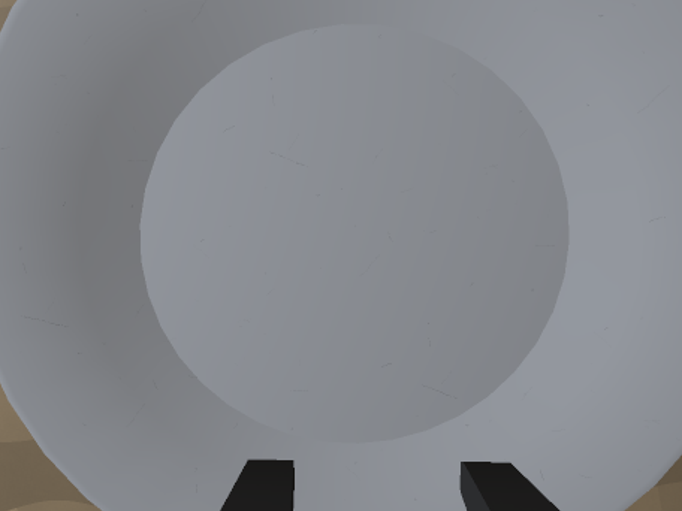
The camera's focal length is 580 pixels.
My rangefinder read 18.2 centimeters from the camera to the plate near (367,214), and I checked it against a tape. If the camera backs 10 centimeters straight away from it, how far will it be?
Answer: 28.2 centimeters
